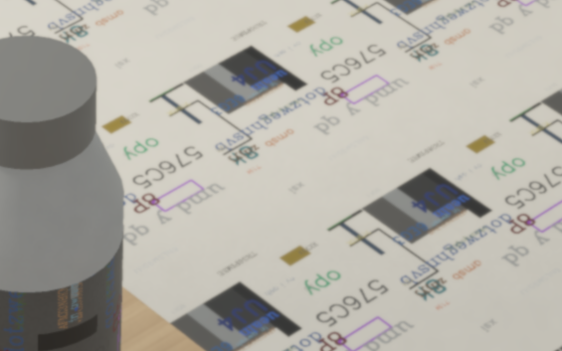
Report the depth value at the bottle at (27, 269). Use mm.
619 millimetres
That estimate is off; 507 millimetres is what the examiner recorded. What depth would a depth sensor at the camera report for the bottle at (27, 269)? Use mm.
507 millimetres
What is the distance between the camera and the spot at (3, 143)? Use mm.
496 millimetres
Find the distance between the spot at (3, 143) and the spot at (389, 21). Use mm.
1006 millimetres
